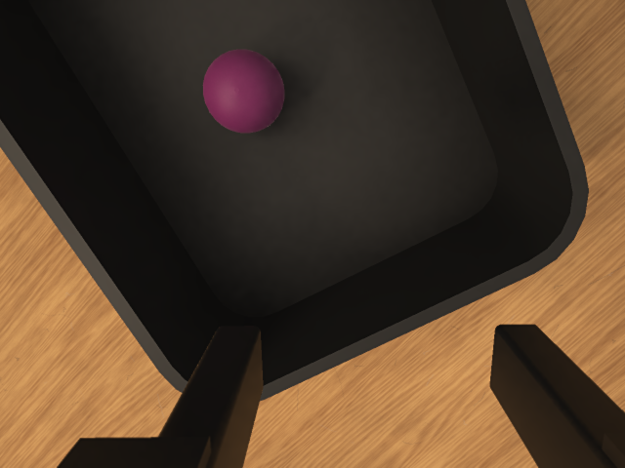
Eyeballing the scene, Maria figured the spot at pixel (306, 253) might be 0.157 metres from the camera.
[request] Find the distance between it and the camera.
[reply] 0.283 metres.
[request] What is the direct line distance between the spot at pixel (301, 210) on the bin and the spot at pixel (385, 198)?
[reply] 0.053 metres.
